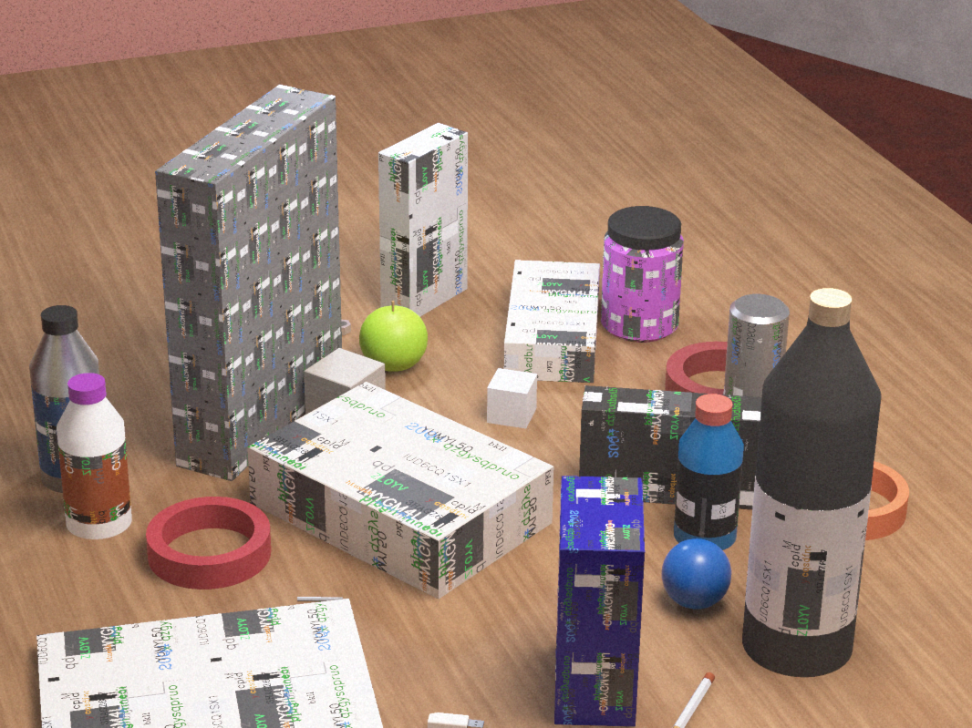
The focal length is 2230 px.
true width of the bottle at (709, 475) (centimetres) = 5
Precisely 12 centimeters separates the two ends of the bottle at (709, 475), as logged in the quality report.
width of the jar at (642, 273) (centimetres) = 7
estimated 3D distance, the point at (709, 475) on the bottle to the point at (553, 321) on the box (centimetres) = 34
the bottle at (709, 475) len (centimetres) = 12
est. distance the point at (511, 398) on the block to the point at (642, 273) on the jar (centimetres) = 20
